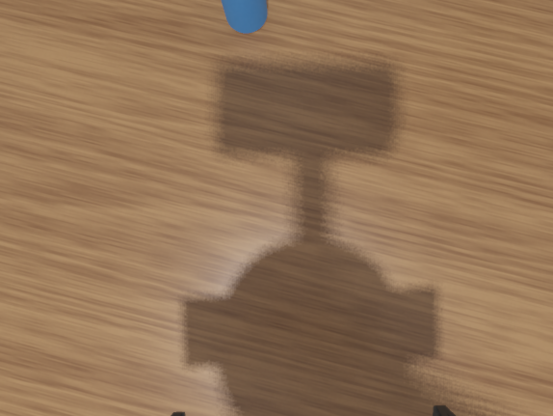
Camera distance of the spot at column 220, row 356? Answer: approx. 19 centimetres
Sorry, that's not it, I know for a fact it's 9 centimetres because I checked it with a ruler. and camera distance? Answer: 9 centimetres
